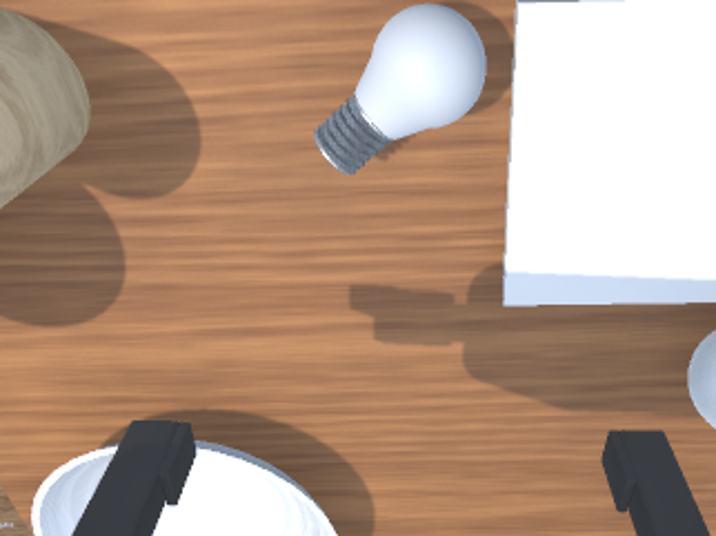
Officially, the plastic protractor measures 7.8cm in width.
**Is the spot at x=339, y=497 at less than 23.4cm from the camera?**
No.

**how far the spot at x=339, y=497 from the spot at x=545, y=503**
About 9.6cm.

